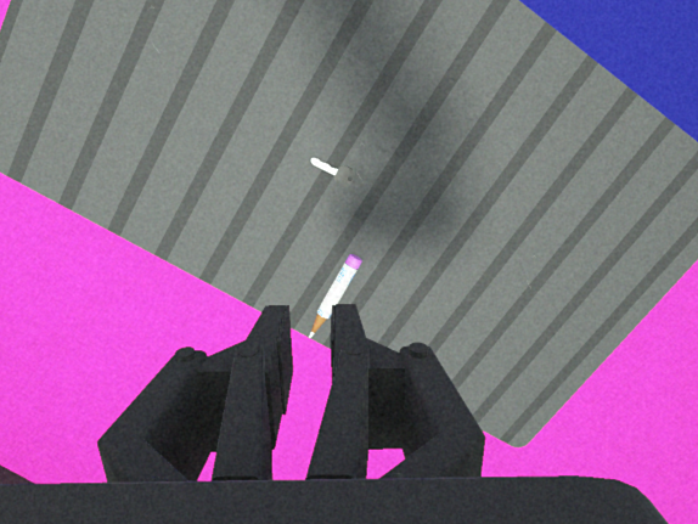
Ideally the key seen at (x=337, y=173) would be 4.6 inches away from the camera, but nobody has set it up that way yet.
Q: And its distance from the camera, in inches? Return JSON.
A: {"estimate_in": 15.6}
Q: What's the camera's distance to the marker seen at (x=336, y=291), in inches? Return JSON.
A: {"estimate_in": 16.7}
